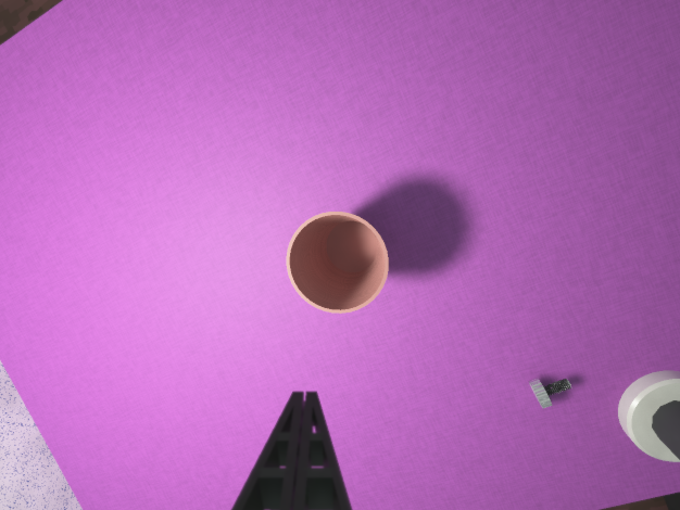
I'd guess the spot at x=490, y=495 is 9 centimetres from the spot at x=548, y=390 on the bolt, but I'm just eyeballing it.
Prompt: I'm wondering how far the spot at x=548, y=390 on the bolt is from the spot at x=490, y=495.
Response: Approximately 15.3 centimetres

